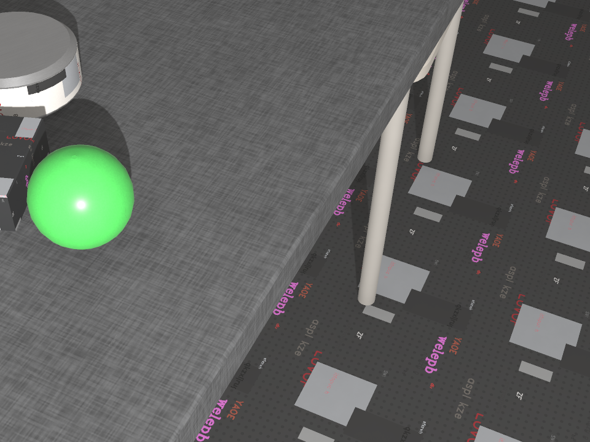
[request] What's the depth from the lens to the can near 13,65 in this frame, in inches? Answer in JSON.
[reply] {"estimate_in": 21.6}
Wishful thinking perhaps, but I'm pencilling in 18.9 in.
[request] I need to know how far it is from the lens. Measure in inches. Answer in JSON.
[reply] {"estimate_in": 21.6}
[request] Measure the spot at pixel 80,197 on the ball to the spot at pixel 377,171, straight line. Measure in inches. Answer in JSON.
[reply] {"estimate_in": 32.1}
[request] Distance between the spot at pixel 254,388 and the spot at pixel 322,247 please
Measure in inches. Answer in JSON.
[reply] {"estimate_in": 12.3}
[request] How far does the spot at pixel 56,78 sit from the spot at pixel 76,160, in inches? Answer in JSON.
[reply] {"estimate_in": 4.8}
